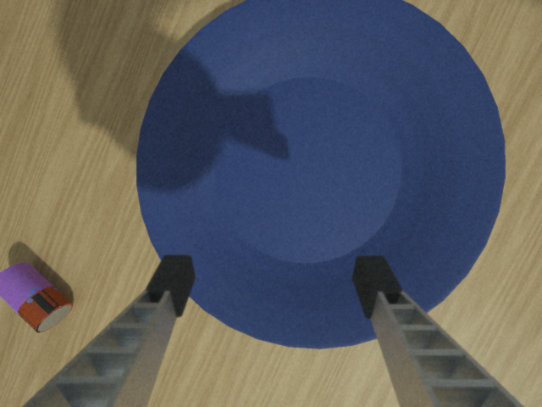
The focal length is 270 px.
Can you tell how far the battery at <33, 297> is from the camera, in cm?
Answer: 19.7 cm.
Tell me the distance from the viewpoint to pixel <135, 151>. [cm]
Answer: 20.9 cm.
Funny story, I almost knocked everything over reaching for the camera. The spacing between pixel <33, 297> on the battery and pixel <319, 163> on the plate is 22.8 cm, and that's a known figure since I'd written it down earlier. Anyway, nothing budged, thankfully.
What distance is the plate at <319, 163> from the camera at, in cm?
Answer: 18.4 cm.
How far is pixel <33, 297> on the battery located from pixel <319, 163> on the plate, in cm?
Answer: 22.8 cm.
